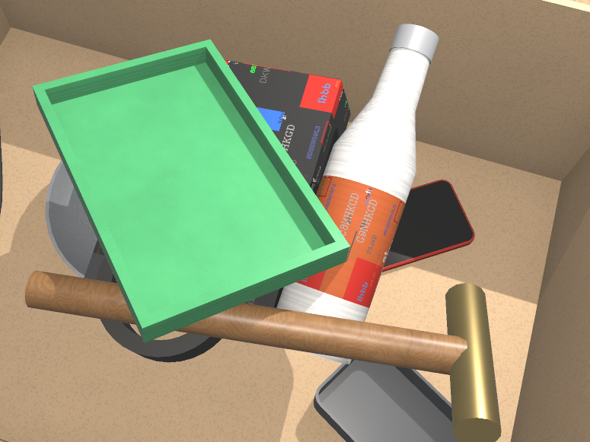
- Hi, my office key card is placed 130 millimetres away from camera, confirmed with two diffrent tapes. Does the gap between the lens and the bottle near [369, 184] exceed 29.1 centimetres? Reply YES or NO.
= YES
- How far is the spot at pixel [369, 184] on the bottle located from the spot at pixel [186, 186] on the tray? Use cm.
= 12.3
